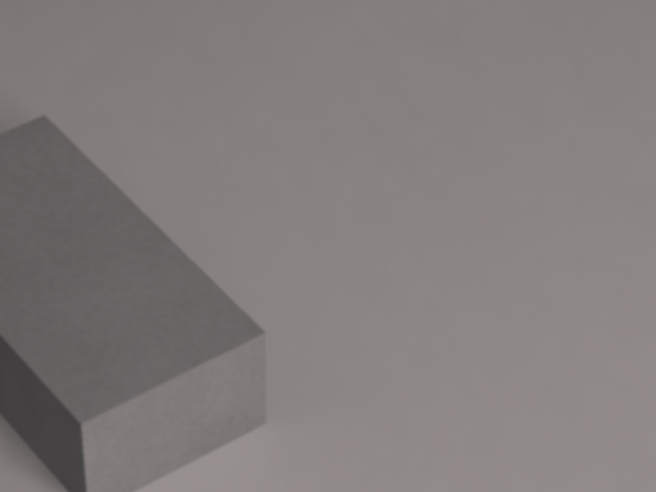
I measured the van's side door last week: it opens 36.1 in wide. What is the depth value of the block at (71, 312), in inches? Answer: 11.7 in
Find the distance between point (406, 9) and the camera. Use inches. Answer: 14.5 in
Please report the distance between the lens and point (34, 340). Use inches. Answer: 11.6 in
